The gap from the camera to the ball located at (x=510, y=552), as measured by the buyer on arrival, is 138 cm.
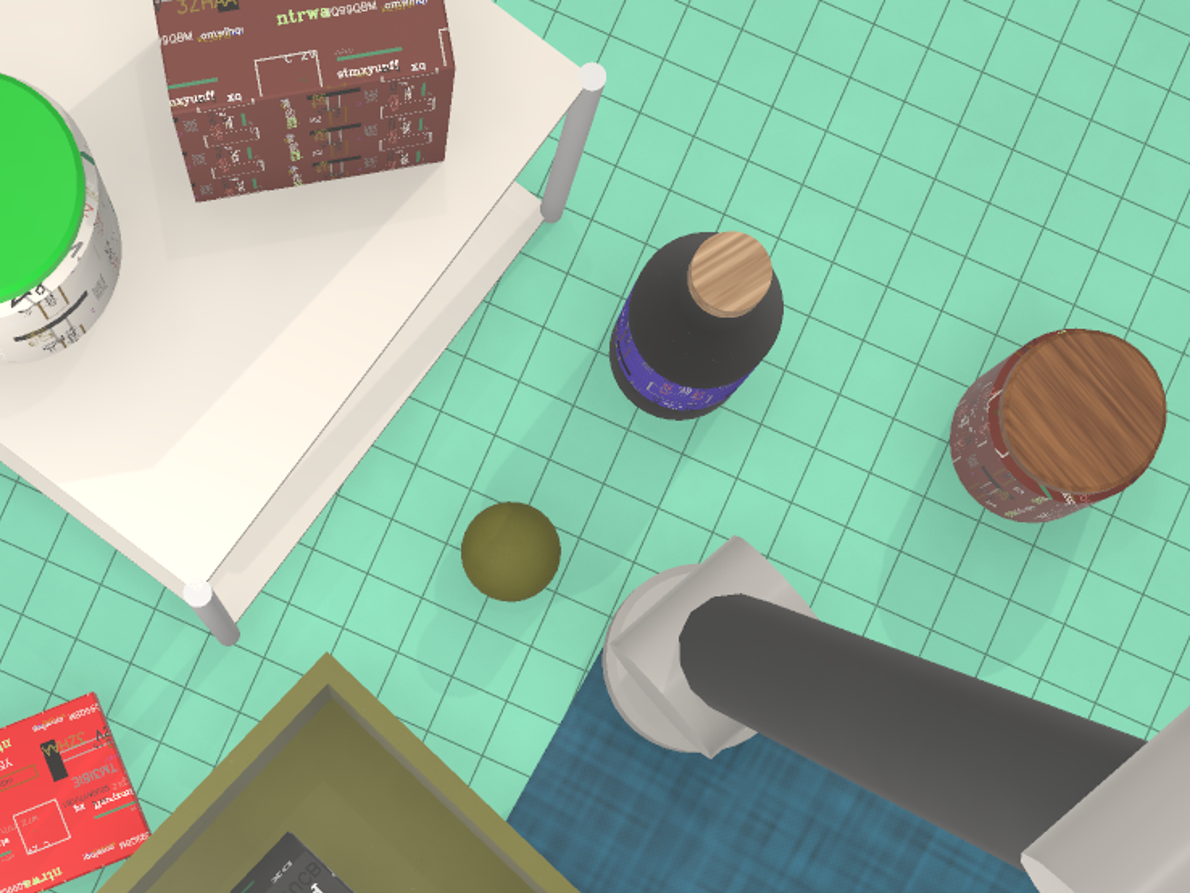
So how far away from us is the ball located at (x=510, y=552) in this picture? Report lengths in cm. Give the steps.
Distance from the camera ≈ 138.0 cm (from the question)
There's nothing to calculate: the depth is 138.0 cm.
